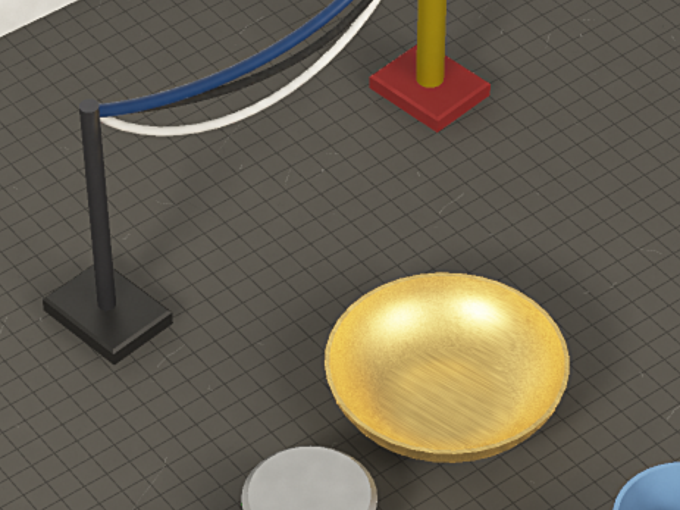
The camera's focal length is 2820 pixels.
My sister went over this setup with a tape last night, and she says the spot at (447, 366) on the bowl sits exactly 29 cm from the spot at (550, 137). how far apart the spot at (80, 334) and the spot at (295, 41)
It comes to 30 cm.

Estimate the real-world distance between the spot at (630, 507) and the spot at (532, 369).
Straight line: 22 cm.

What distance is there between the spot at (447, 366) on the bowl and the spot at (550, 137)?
It comes to 29 cm.

